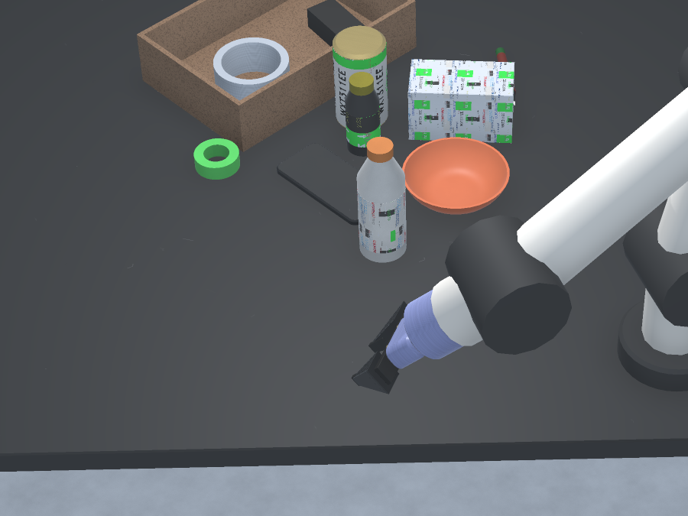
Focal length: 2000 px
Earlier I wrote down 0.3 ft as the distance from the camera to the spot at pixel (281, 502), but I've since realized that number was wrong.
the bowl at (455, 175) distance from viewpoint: 8 ft
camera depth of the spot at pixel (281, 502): 9.6 ft
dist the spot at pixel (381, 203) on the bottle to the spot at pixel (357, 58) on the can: 0.8 ft
